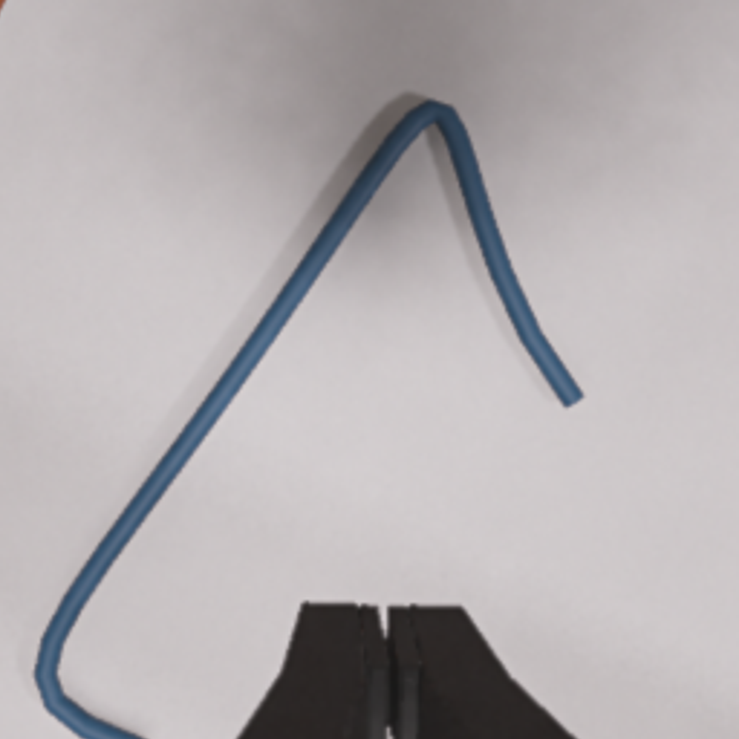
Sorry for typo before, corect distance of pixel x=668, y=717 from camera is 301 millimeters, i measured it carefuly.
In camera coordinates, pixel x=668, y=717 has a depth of 301 millimeters.
